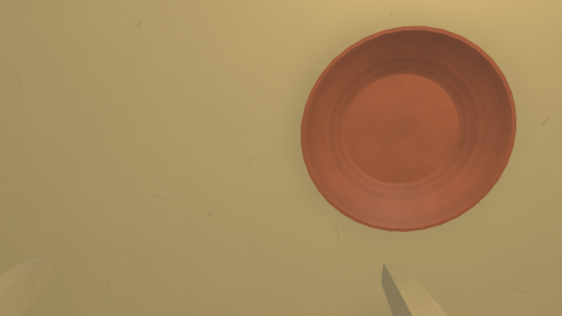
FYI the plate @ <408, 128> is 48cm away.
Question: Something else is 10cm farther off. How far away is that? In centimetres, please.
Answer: 58cm

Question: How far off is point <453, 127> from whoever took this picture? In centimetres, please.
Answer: 47.5cm

